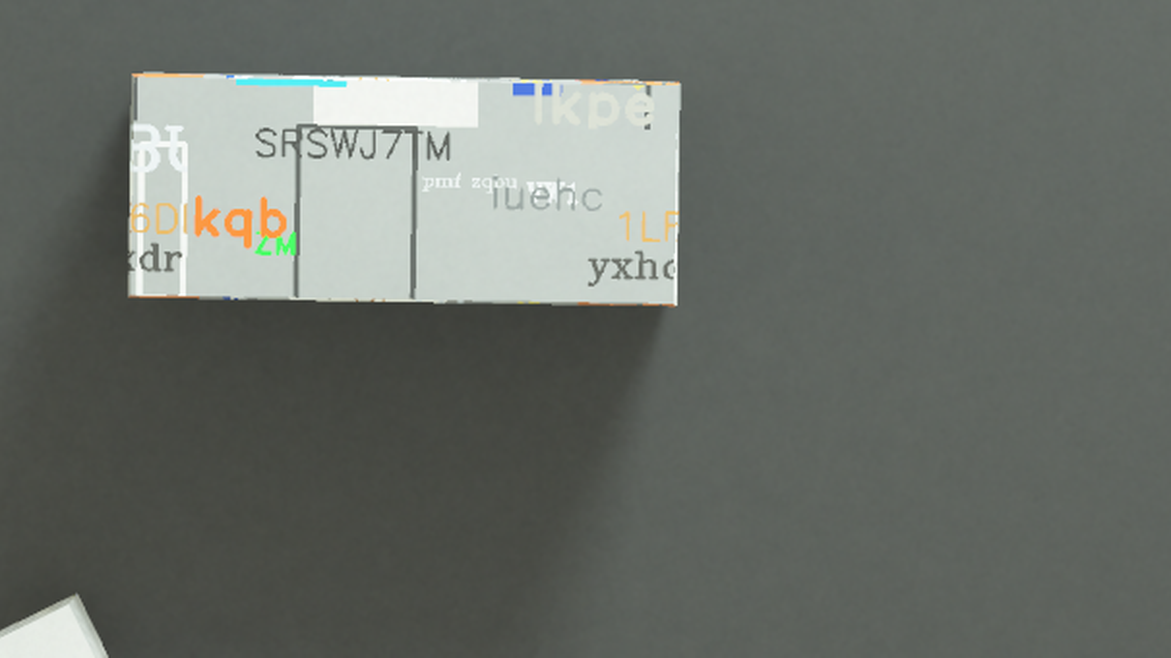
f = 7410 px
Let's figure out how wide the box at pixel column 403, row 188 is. 0.07m
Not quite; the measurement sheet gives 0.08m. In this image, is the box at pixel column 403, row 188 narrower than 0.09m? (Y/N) Y
